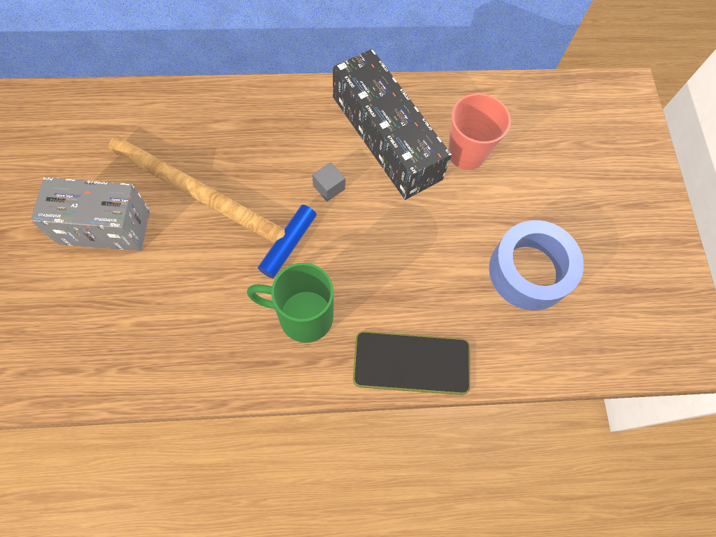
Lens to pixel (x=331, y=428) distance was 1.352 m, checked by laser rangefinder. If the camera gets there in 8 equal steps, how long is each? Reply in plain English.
Going by the figure you gave, it's 0.169 m.

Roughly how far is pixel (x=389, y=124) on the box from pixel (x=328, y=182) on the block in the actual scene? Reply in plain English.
Going straight from pixel (x=389, y=124) on the box to pixel (x=328, y=182) on the block covers 0.123 m.

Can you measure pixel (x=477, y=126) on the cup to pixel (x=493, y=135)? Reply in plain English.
Between pixel (x=477, y=126) on the cup and pixel (x=493, y=135), the distance is 0.034 m.

